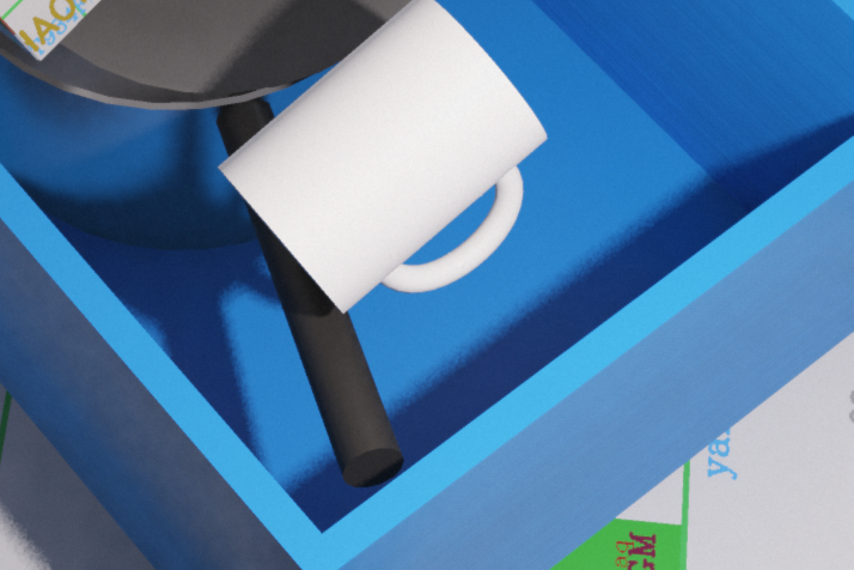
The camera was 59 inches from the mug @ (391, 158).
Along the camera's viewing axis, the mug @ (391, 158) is 59 inches out.
